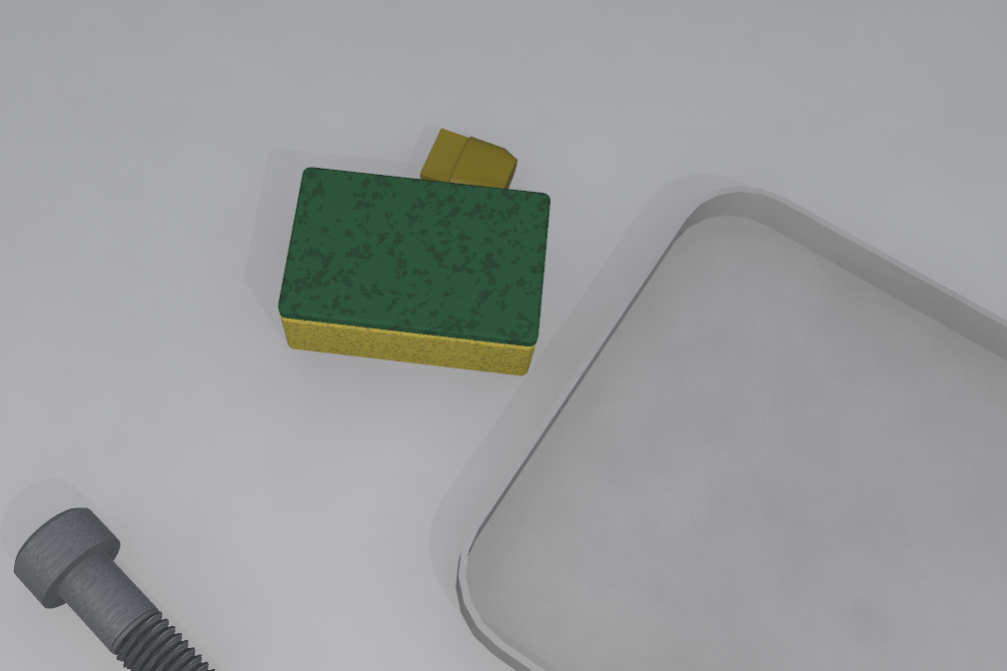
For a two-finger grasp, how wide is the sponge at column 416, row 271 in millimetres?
88 millimetres.

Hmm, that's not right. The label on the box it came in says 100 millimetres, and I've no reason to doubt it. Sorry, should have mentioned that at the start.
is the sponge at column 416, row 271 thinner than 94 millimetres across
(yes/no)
No.

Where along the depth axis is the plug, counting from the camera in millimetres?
470 millimetres.

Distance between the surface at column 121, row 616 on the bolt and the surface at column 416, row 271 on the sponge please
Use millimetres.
168 millimetres.

